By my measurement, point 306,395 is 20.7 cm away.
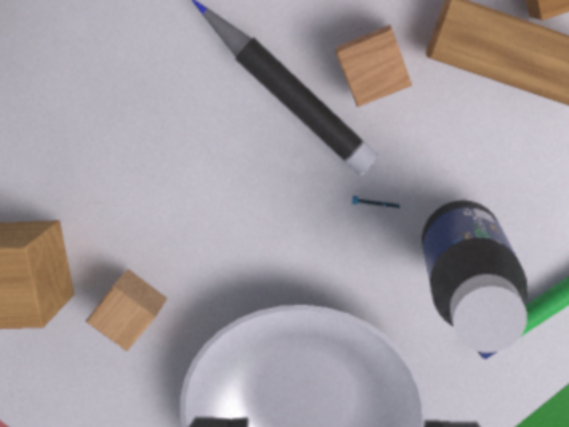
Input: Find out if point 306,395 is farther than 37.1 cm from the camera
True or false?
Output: False
